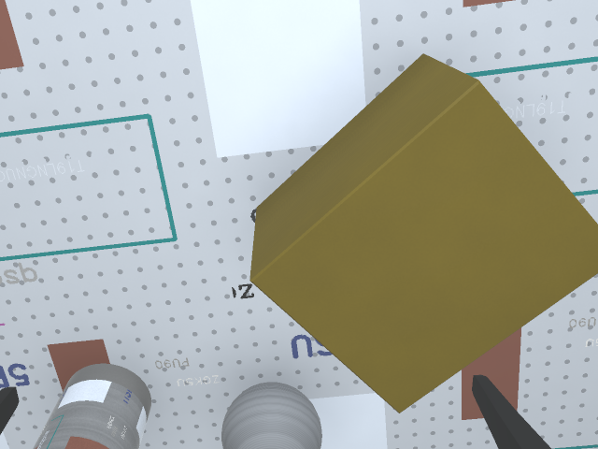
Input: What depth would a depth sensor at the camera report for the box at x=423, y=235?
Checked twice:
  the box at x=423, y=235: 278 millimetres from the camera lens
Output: The camera is 278 millimetres from the box at x=423, y=235.
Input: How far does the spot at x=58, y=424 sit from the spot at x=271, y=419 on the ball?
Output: Straight line: 142 millimetres.
